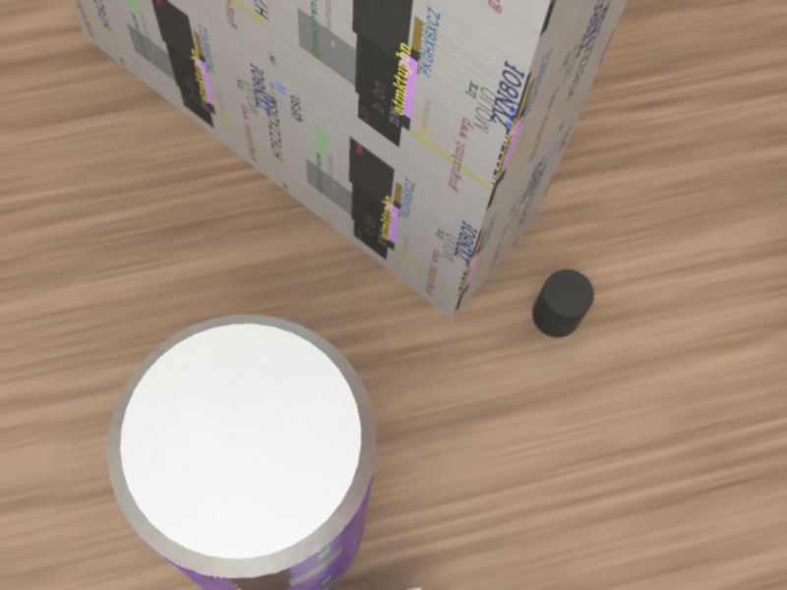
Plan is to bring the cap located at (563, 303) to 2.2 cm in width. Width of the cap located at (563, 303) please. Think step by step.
Depth ~ 37.7 cm
Edge pixels: (540, 292), (585, 314)
Apparent size = sqrt((585 - 540)**2 + (314 - 292)**2) = 50 px
Focal length ~ 1050 px
True size = depth * apparent size / focal length = 37.7 * 50 / 1050 = 1.8 cm
